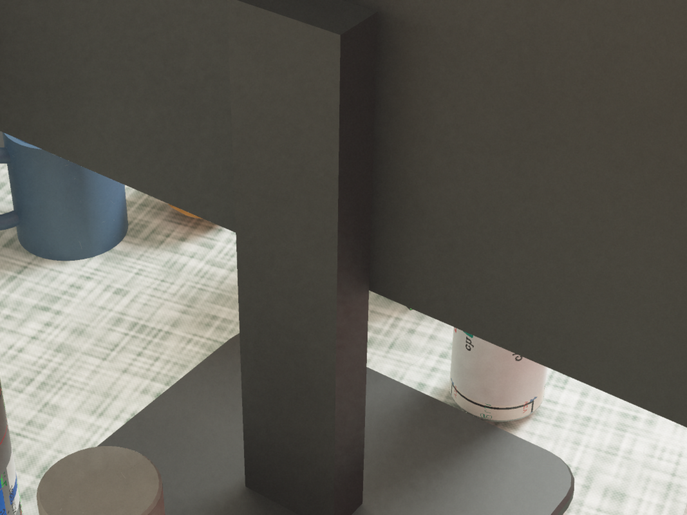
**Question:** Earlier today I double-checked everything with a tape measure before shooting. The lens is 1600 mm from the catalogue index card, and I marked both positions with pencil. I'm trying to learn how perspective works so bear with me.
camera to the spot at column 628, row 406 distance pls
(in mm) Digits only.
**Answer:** 786

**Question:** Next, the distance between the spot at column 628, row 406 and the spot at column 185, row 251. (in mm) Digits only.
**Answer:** 296

